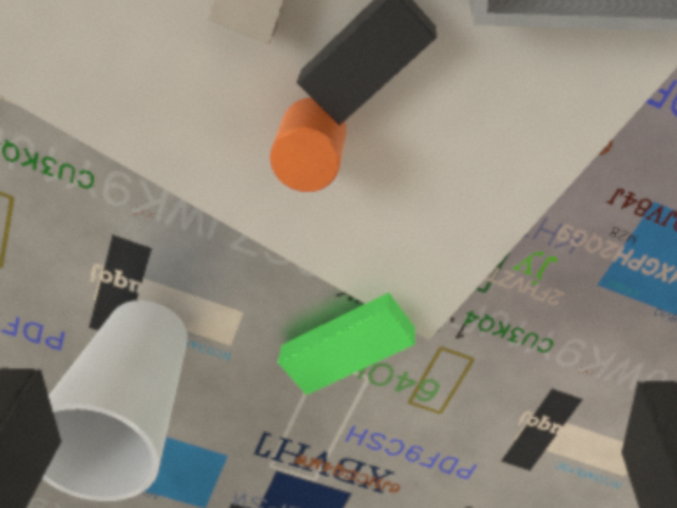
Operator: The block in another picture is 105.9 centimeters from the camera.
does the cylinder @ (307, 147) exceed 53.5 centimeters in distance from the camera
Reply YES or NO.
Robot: NO
